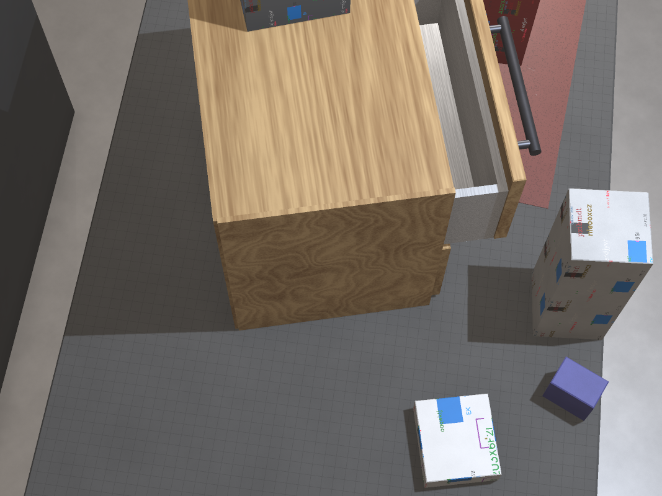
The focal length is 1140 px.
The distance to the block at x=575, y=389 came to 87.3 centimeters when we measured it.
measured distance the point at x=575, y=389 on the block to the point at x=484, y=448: 8.4 centimeters
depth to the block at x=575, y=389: 87.3 centimeters
